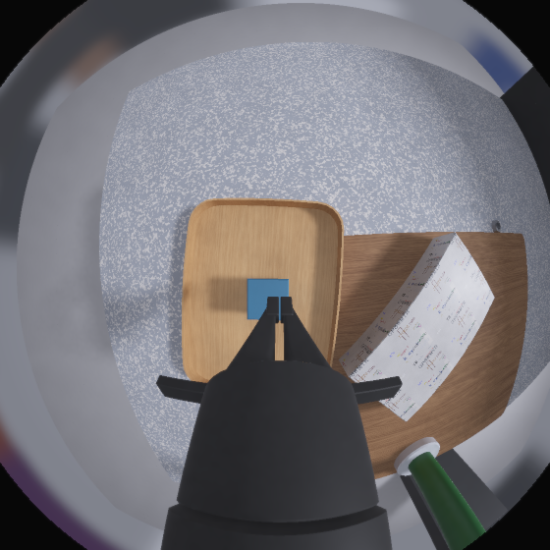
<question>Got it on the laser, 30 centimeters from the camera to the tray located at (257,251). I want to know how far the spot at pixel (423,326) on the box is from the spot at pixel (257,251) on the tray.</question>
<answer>26 centimeters.</answer>
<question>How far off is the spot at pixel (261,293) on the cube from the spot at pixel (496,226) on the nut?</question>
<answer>52 centimeters.</answer>
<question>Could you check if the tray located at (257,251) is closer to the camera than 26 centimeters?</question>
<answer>No.</answer>
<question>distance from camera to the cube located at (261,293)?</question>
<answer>25 centimeters.</answer>
